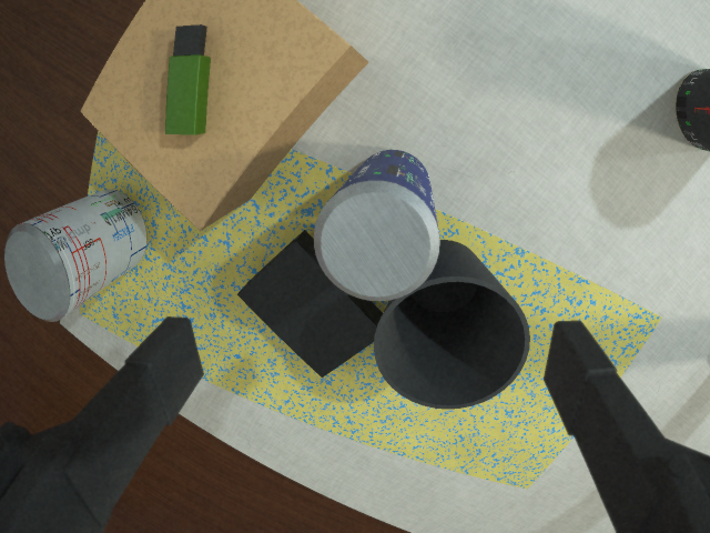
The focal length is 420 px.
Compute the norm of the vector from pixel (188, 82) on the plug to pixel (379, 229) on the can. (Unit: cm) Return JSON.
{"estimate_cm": 12.7}
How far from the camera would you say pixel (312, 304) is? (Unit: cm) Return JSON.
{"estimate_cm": 30.9}
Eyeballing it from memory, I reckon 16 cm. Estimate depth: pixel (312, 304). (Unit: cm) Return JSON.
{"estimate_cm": 30.9}
